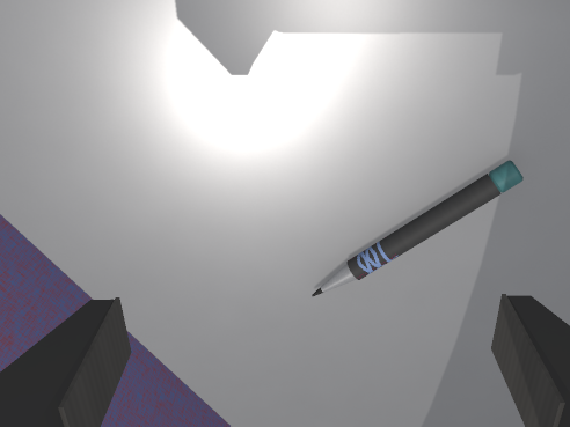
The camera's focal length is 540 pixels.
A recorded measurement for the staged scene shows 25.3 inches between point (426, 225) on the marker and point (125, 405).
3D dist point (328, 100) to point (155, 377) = 28.1 inches
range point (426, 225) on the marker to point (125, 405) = 25.3 inches
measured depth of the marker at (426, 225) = 9.8 inches
